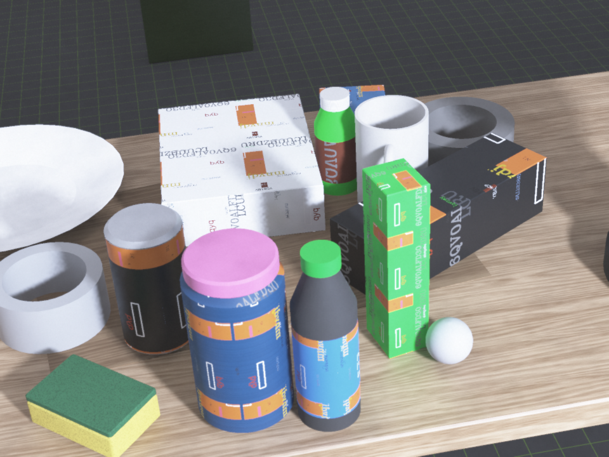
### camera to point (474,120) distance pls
1.219 m

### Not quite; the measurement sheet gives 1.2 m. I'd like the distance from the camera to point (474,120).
1.2 m

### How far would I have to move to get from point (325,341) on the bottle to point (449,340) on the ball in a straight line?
0.134 m

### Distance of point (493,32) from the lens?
3.486 m

